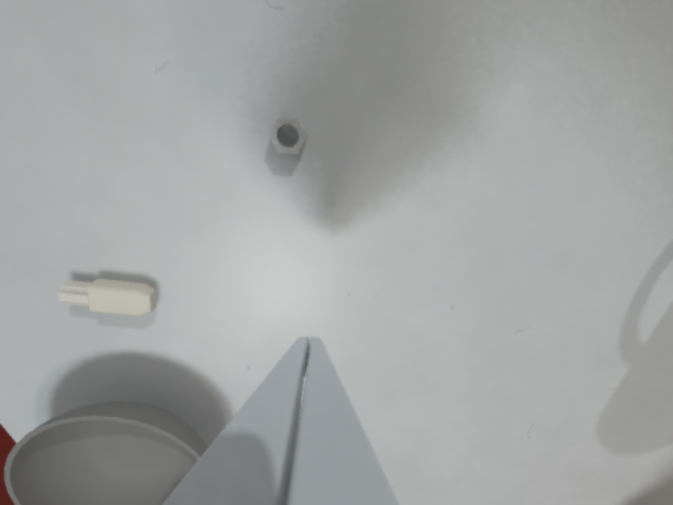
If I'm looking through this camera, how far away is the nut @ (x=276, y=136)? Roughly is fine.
The nut @ (x=276, y=136) sits about 15 centimeters away.

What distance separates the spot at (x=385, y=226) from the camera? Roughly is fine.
That's 18 centimeters.

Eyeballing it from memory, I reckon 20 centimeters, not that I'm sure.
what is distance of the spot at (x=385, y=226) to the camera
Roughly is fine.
About 18 centimeters.

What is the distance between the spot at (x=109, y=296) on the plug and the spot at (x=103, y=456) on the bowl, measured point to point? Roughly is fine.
14 centimeters

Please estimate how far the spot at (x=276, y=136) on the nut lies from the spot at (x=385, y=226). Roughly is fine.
My estimate is 8 centimeters.

